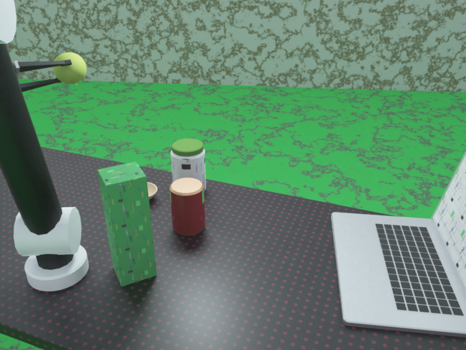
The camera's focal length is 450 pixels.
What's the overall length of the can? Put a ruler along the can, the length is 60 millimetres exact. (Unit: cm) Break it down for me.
Actual size = 6.0 cm (as stated)
There's nothing to calculate: the length is 6.0 cm.
